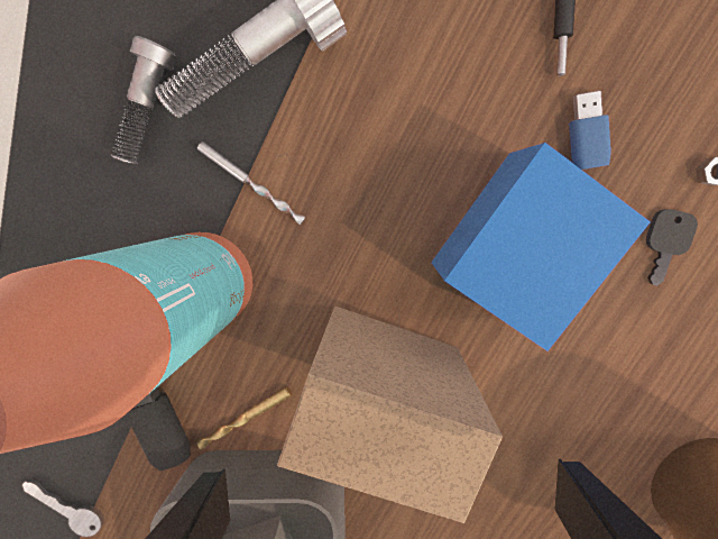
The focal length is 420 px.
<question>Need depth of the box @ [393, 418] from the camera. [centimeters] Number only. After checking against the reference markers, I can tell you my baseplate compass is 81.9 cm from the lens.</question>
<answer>14.8</answer>
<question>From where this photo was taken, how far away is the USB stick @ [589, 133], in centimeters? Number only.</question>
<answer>20.3</answer>
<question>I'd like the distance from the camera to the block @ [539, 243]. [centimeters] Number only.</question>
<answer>17.6</answer>
